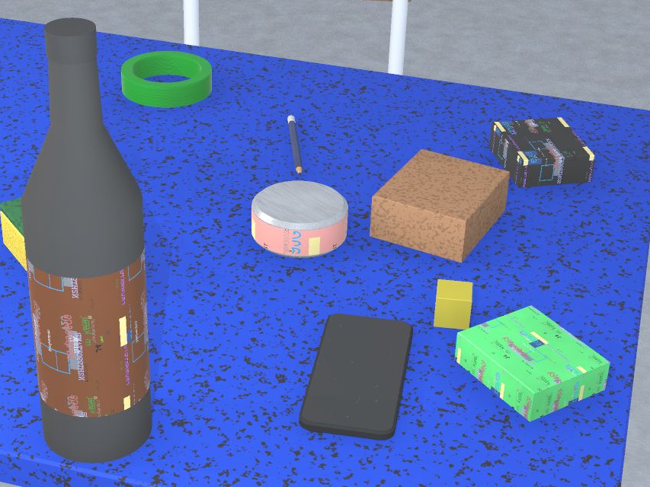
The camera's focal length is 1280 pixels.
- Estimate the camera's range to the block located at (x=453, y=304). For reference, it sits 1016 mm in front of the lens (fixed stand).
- 1016 mm
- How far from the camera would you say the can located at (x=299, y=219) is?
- 1099 mm
